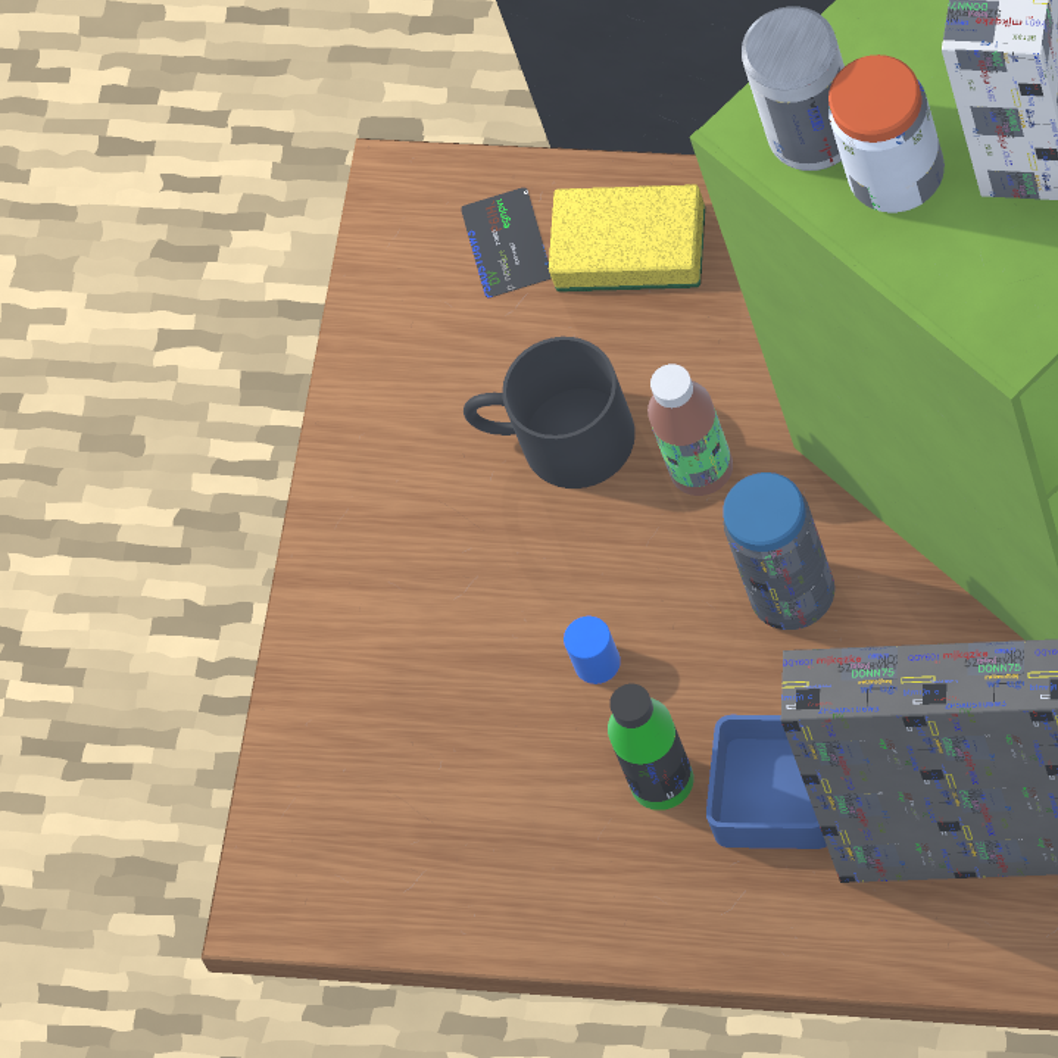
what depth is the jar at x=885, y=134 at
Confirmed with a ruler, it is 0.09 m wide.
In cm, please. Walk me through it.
Real size ≈ 9.0 cm (from the question)
Edges: (837, 147), (932, 120)
Size in the image = √((932 - 837)² + (147 - 120)²) = 99 px
Focal length ≈ 7420 px
Distance from the camera = focal length × real size / size in the image = 7420 × 9.0 / 99 = 674.5 cm
